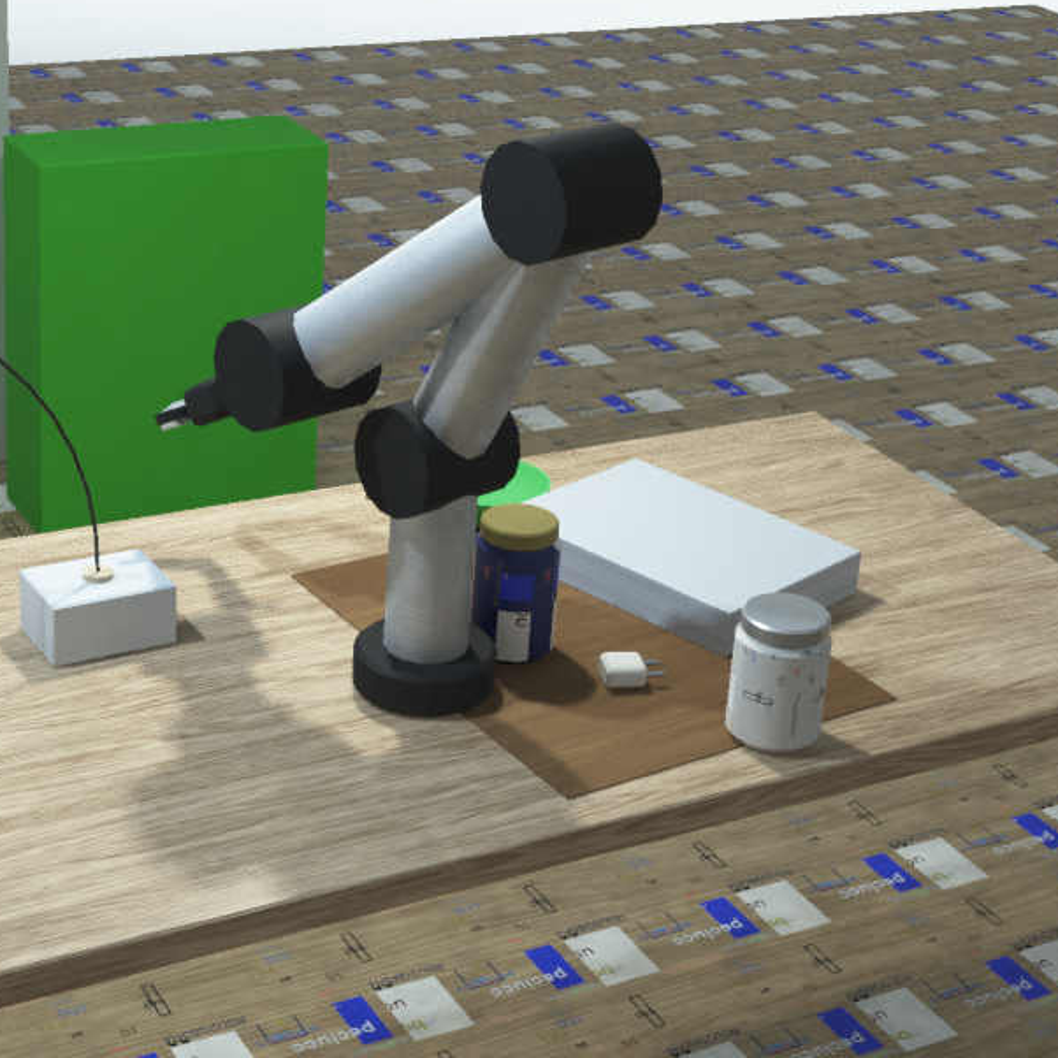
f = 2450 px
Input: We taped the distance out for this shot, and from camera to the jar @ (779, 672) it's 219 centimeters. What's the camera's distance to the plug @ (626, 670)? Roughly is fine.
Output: 231 centimeters.
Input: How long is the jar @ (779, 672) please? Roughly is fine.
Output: 14 centimeters.
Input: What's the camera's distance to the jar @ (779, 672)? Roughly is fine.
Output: 219 centimeters.
